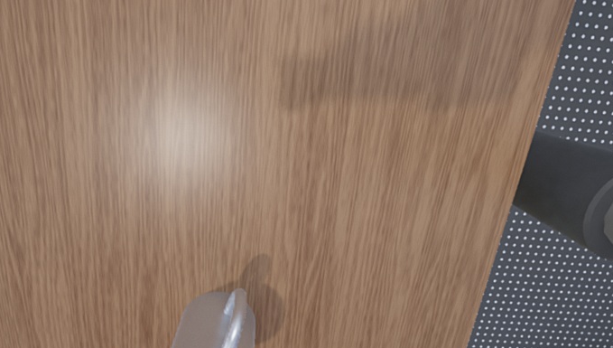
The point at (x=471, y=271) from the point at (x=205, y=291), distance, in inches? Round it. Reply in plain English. Straight-line distance, the point at (x=471, y=271) to the point at (x=205, y=291): 10 in.
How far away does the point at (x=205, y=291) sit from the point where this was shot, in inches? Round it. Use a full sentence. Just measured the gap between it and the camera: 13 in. The depth at the point at (x=205, y=291) is 13 in.
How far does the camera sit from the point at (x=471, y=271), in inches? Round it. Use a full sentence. Relative to the camera, the point at (x=471, y=271) sits at a depth of 14 in.
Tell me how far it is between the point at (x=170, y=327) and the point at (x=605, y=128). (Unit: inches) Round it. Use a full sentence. A string stretched from the point at (x=170, y=327) to the point at (x=605, y=128) would measure 51 in.
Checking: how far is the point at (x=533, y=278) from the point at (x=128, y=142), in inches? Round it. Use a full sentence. Measured point to point, the point at (x=533, y=278) and the point at (x=128, y=142) are 54 in apart.
